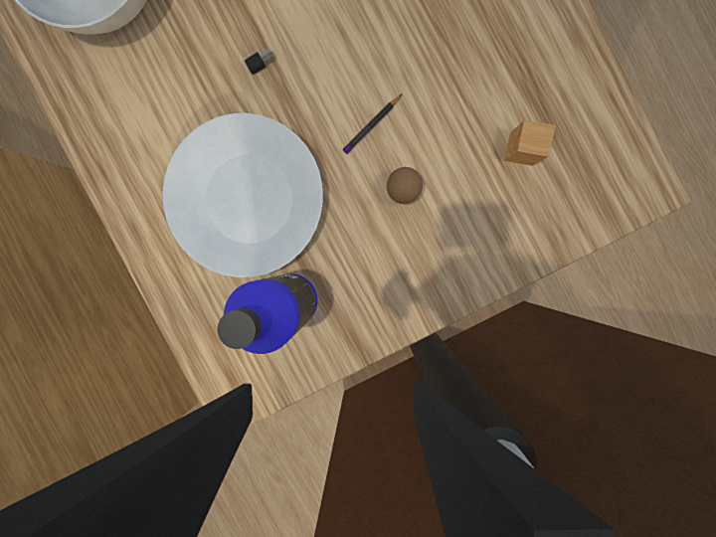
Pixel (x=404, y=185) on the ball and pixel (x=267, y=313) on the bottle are 203 millimetres apart.
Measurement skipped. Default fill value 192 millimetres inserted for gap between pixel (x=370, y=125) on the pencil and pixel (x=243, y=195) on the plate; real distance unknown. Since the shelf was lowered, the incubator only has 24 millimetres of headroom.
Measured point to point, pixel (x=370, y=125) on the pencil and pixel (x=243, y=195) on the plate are 183 millimetres apart.
